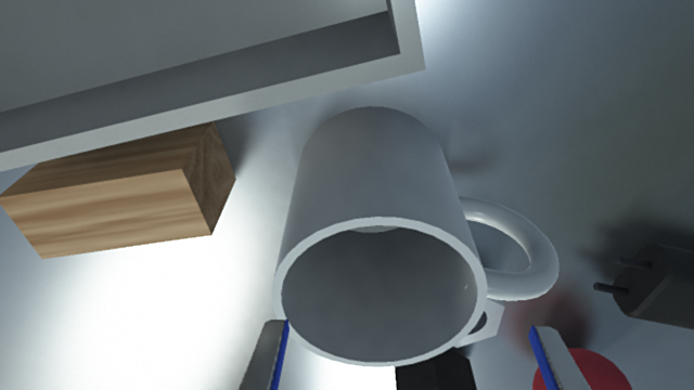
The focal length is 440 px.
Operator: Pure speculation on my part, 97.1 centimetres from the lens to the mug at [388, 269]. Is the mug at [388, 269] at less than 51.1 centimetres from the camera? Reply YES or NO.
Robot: YES
